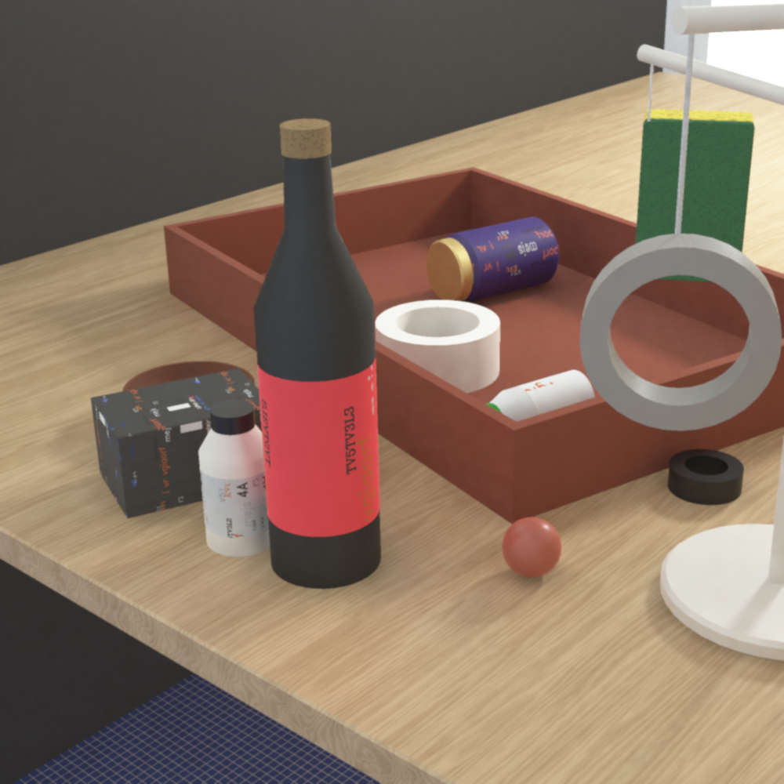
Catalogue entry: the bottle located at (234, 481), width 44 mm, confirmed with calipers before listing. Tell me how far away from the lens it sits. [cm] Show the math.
True span ≈ 4.4 cm (your figure)
Edge pixels: (200, 480), (264, 475)
Apparent span = √((264 - 200)² + (480 - 475)²) = 64 px
Focal length ≈ 1310 px
Distance = focal length × true span / apparent span = 1310 × 4.4 / 64 = 90.1 cm
